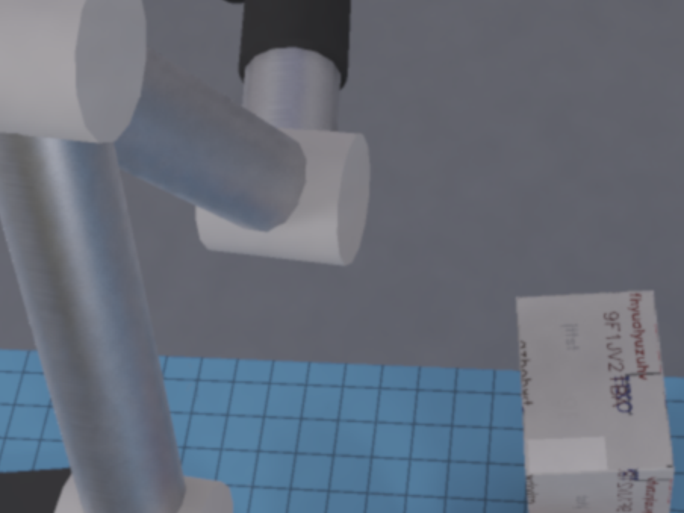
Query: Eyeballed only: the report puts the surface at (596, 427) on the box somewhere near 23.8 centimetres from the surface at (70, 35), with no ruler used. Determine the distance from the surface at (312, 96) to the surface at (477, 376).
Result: About 24.8 centimetres.
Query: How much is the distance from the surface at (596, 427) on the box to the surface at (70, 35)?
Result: About 33 centimetres.
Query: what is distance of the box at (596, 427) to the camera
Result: About 69.6 centimetres.
